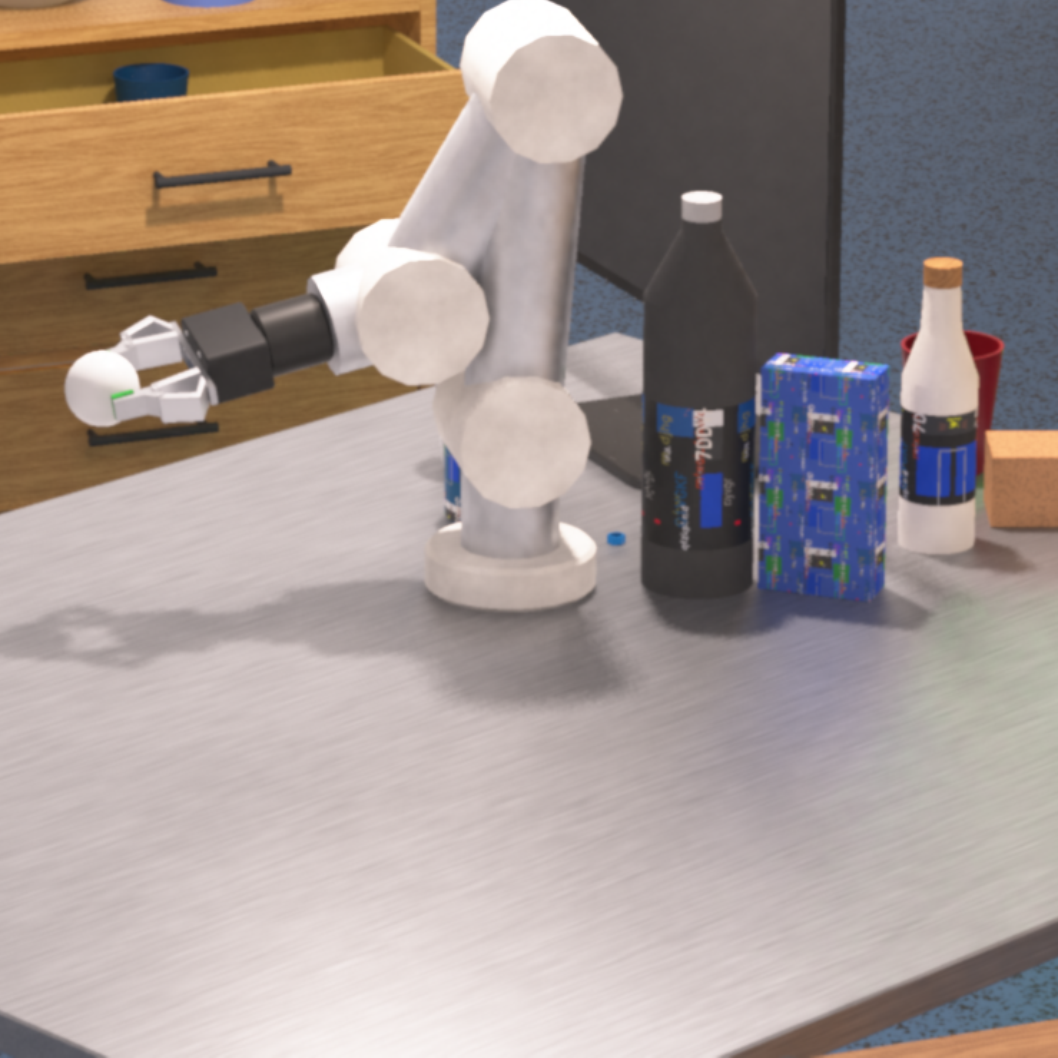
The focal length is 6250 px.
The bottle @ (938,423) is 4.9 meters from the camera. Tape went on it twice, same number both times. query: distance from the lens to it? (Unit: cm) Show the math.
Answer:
Distance from the camera ~ 490.0 cm (as stated)
So the depth is 490.0 cm.
